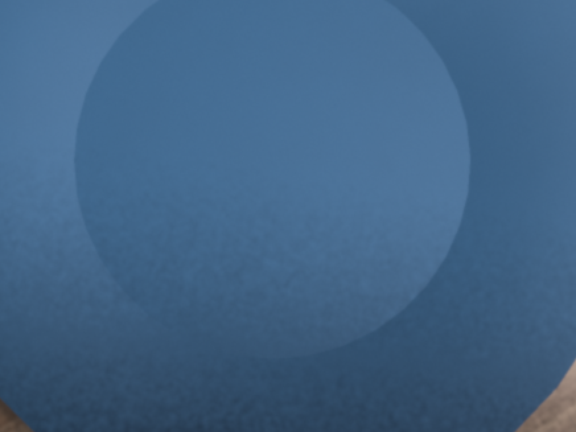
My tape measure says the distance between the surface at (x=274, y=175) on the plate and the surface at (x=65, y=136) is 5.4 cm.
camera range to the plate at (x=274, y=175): 20.3 cm.
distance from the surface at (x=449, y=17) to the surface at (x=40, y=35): 10.4 cm.
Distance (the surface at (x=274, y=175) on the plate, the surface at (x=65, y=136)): 5.4 cm.
